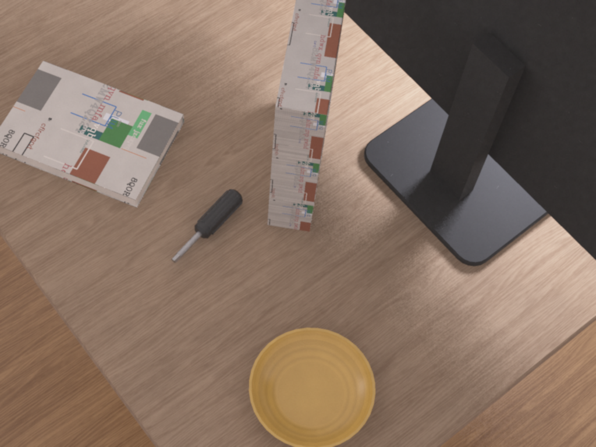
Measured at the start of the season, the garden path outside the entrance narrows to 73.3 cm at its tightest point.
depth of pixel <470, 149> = 123.4 cm
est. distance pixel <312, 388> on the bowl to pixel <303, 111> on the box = 33.7 cm
